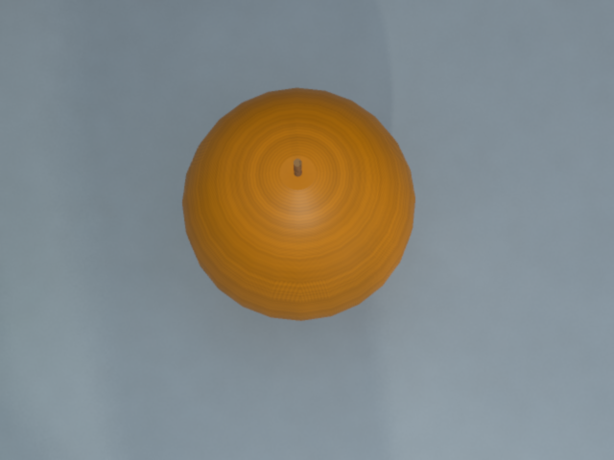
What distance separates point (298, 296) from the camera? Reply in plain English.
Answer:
414 mm from the camera.
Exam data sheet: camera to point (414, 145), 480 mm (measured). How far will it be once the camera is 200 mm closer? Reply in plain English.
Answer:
That would be 280 mm.
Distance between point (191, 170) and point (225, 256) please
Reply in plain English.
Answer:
I get 33 mm.
